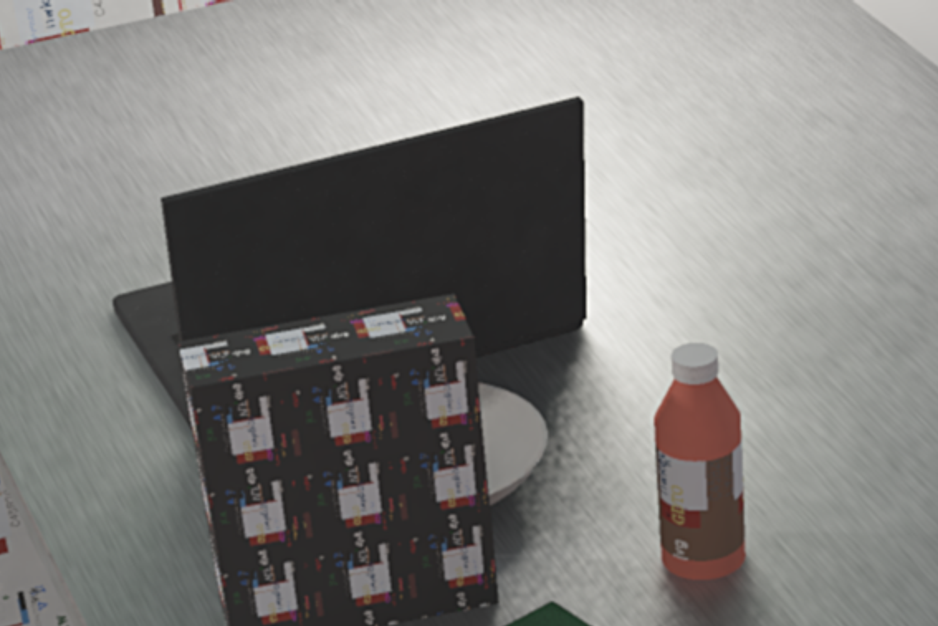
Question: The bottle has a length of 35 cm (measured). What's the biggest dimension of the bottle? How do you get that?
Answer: Actual size ~ 35.0 cm (from the question)
So the length is 35.0 cm.
